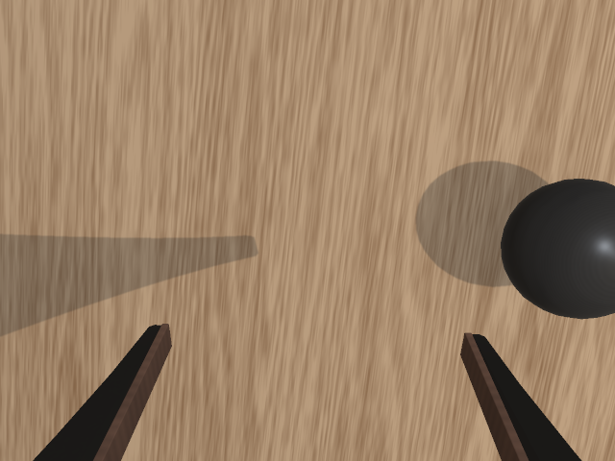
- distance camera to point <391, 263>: 0.168 m
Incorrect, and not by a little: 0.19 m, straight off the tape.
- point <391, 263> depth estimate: 0.19 m
